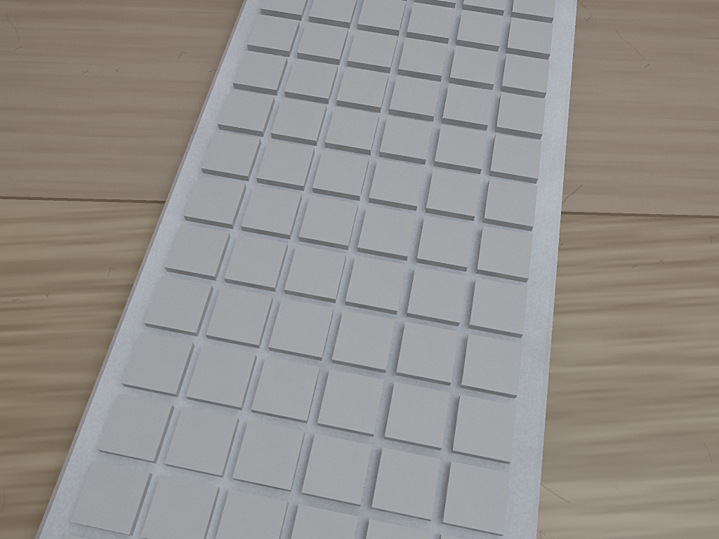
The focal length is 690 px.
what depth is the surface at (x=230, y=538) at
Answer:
roughly 7 inches
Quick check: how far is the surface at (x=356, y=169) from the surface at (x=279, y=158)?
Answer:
roughly 1 inch
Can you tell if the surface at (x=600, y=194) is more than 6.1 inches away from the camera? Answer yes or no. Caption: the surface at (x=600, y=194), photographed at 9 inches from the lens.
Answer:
yes
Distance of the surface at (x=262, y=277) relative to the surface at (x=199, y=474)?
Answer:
roughly 2.2 inches
